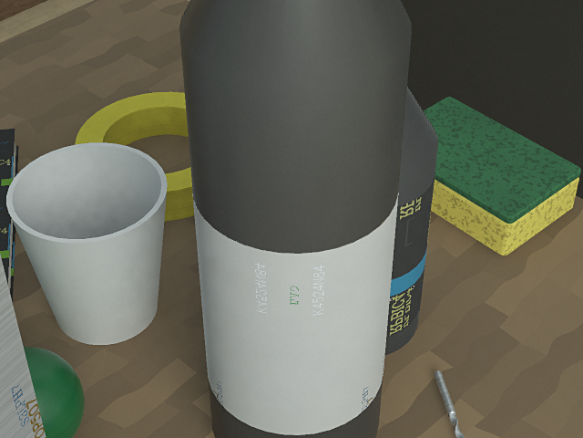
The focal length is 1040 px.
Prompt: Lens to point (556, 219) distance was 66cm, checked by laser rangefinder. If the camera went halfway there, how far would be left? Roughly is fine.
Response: It works out to 33cm.

